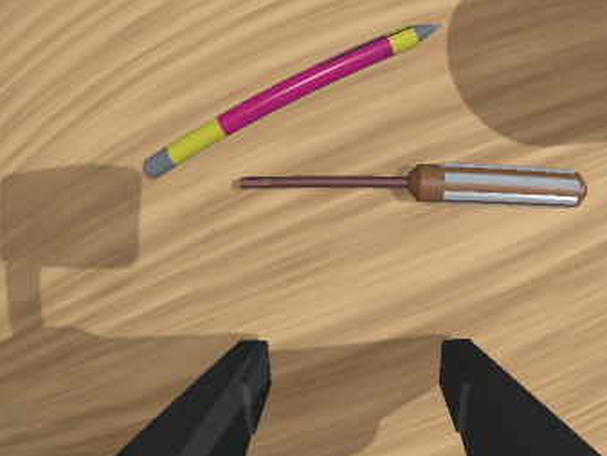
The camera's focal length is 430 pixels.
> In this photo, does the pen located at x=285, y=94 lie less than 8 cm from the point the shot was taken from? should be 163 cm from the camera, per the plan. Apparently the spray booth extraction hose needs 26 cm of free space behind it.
No.
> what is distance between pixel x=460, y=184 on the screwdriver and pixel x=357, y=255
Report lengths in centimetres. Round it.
4 cm.
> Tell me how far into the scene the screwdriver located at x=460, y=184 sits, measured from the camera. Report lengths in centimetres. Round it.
12 cm.
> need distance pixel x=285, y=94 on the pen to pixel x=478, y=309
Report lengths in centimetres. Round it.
10 cm.
